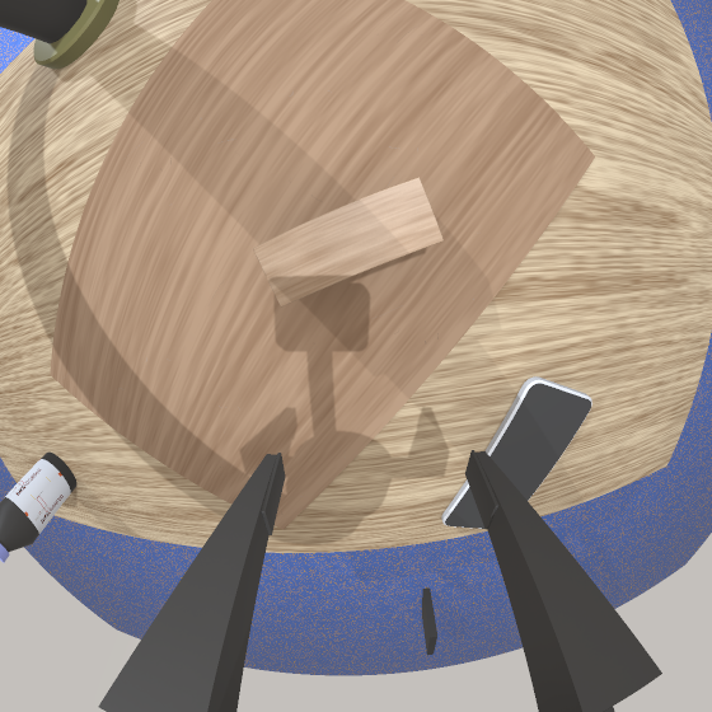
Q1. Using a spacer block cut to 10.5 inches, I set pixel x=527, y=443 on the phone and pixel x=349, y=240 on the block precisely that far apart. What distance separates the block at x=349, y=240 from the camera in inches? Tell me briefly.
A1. It's 7.5 inches away.

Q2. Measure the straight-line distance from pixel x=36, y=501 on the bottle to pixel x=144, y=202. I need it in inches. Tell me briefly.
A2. I get 17.3 inches.

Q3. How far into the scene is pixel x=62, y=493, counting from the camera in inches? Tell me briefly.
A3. That's 12.5 inches.

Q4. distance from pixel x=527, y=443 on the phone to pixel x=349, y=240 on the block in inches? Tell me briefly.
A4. 10.5 inches, as you mentioned.

